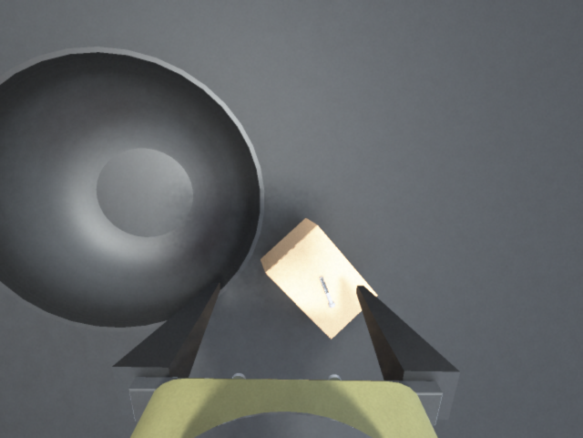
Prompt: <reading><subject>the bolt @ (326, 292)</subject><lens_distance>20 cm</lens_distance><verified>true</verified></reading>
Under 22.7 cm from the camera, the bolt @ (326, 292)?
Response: Yes

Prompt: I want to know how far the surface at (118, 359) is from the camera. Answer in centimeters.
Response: 21 cm

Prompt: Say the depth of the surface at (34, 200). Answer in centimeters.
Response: 16.6 cm

